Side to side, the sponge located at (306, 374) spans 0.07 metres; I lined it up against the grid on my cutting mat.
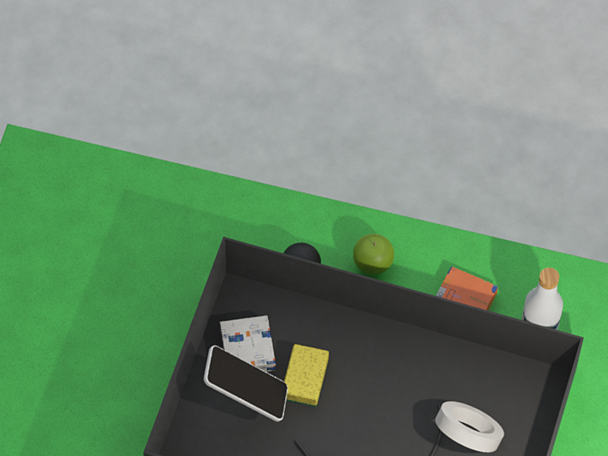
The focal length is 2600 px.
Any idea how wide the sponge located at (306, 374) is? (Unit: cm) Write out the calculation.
Actual span: about 7.0 cm, as given
No estimate is needed, so the answer is 7.0 cm.
